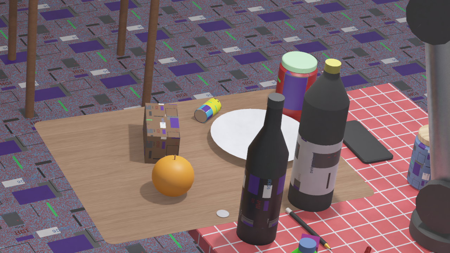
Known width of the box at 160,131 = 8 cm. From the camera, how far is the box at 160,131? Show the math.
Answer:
Physical span = 8.0 cm (your figure)
Edge pixels: (143, 133), (179, 131)
Apparent span = √((179 - 143)² + (133 - 131)²) = 36 px
Focal length ≈ 1270 px
Distance = focal length · physical span / apparent span = 1270 · 8.0 / 36 = 282.2 cm
